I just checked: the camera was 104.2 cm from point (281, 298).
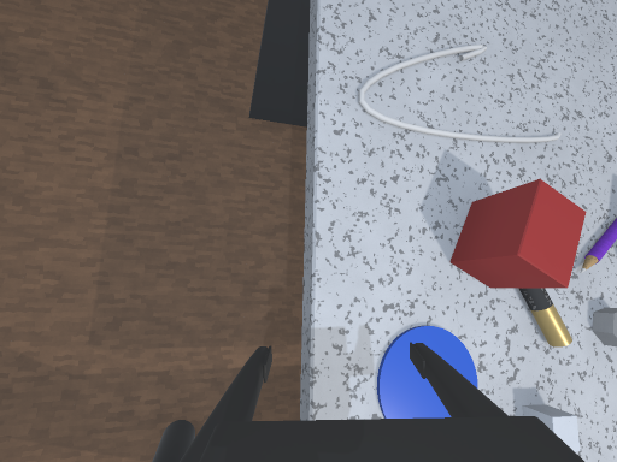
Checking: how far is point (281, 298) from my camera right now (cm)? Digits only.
104.2
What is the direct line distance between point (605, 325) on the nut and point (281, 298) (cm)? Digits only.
84.9
